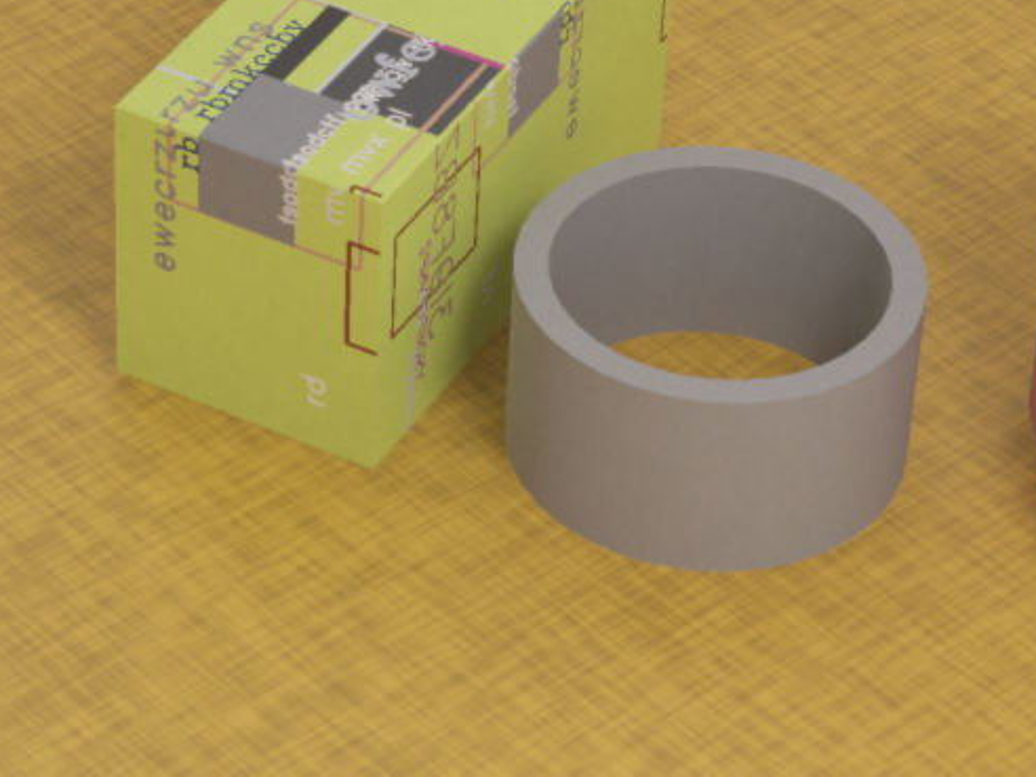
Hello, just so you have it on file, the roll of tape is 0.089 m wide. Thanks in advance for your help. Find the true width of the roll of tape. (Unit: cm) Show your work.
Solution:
Physical span ≈ 8.9 cm, as given
So the width is 8.9 cm.
